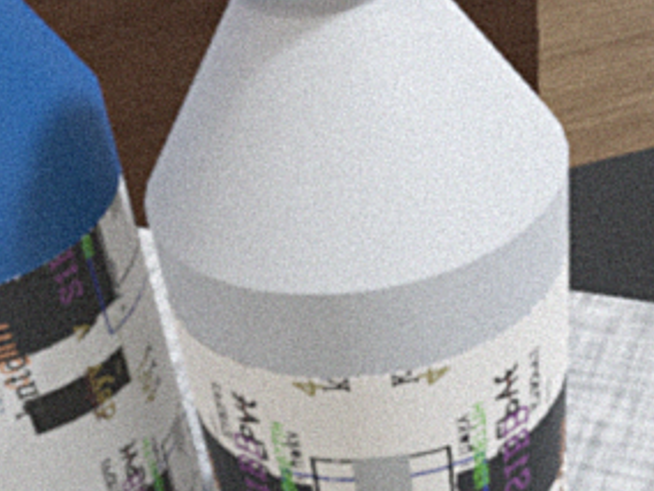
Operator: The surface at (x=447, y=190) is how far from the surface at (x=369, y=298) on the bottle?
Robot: 0.7 inches
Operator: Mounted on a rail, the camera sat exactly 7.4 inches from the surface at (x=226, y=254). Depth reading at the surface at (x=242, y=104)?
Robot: 7.3 inches
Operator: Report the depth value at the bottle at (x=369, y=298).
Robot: 7.2 inches
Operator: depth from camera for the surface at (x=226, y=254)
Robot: 7.4 inches
